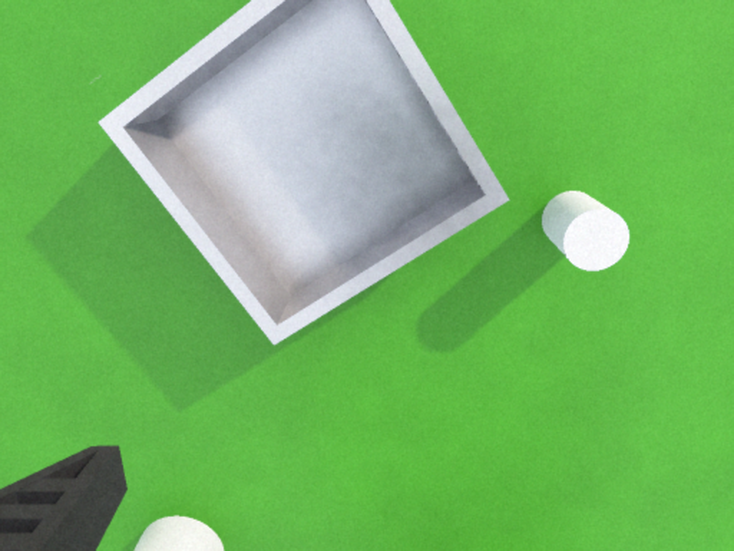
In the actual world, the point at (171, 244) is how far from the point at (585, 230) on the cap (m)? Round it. 0.16
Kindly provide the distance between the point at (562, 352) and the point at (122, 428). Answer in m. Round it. 0.2
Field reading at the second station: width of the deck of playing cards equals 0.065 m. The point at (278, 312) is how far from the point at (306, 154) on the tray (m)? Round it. 0.06
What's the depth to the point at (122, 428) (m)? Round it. 0.26
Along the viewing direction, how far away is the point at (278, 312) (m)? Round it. 0.21
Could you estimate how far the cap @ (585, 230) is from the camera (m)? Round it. 0.19
